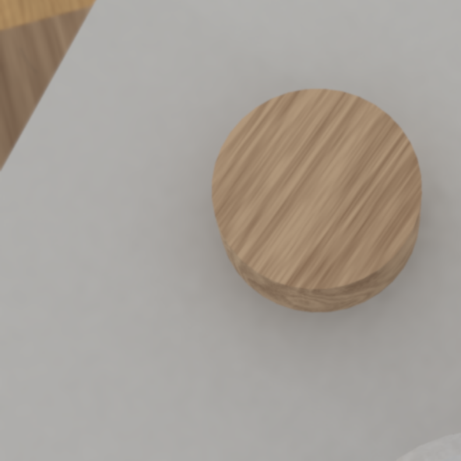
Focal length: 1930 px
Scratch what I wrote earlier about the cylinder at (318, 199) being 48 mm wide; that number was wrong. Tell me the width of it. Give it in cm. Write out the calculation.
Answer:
Depth ≈ 43.4 cm
Edges: (212, 200), (420, 200)
Apparent span = 420 - 212 = 208 px
Real span = depth × apparent span / focal length = 43.4 × 208 / 1930 = 4.7 cm
